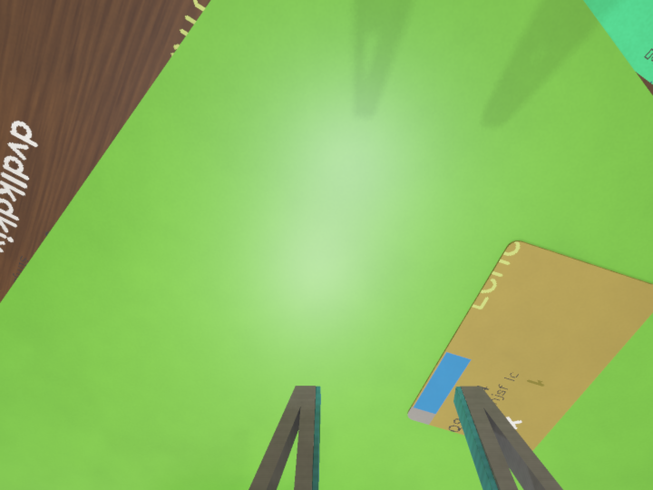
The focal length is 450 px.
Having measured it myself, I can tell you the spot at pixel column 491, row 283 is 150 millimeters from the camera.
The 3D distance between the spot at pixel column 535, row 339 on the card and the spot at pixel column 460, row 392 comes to 83 millimeters.
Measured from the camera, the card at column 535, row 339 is 160 millimeters away.
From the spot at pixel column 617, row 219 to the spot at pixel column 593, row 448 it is 106 millimeters.
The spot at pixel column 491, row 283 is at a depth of 150 millimeters.
